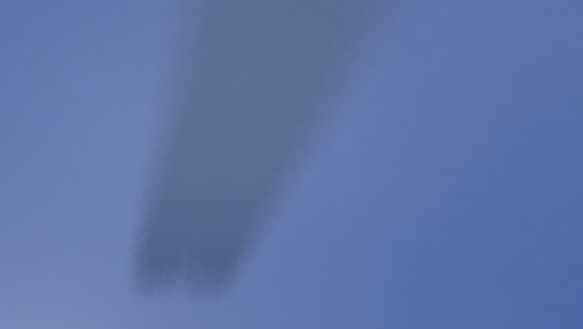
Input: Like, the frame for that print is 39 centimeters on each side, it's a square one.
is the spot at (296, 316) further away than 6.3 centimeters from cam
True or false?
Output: true
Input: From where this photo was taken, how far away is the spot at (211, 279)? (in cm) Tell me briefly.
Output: Along the camera's viewing axis, the spot at (211, 279) is 9.1 centimeters out.
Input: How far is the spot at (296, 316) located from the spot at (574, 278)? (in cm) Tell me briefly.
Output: The straight-line distance between the spot at (296, 316) and the spot at (574, 278) is 3.5 centimeters.
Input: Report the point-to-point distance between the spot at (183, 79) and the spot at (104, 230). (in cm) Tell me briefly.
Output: A string stretched from the spot at (183, 79) to the spot at (104, 230) would measure 2.1 centimeters.
